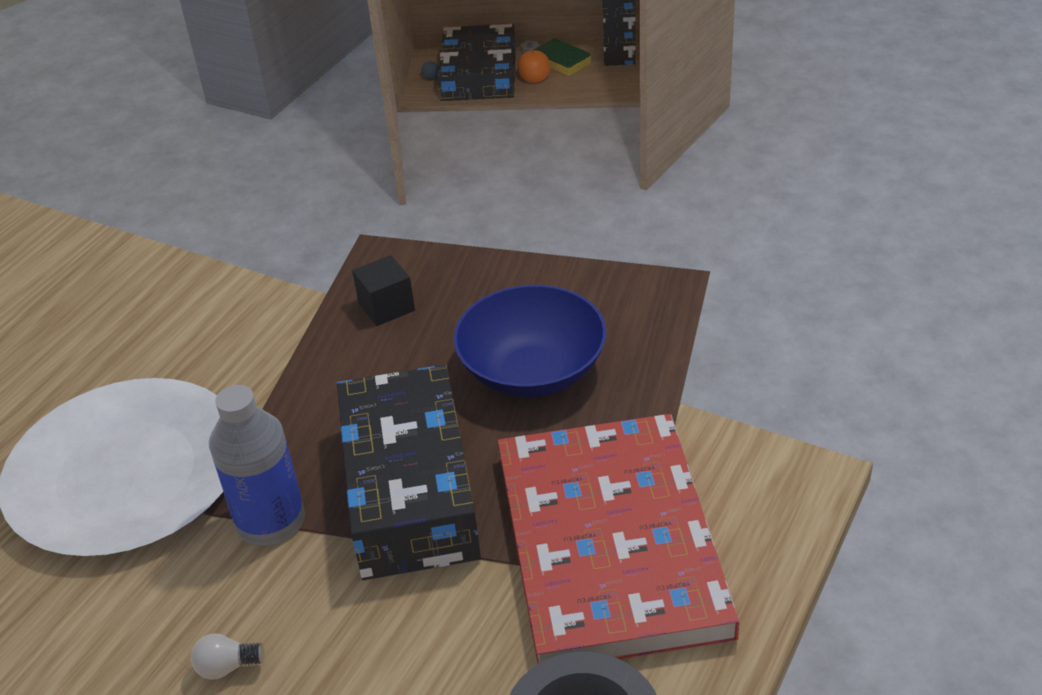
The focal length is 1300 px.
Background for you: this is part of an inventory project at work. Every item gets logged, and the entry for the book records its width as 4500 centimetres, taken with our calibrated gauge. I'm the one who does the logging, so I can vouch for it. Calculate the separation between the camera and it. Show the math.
4500 centimetres can't be right, so I'll go by the picture.
True size ≈ 15.6 cm
Endpoints: (518, 557), (707, 523)
Apparent size = √((707 − 518)² + (557 − 523)²) = 192 px
Depth = focal length × true size / apparent size = 1300 × 15.6 / 192 = 105.6 cm
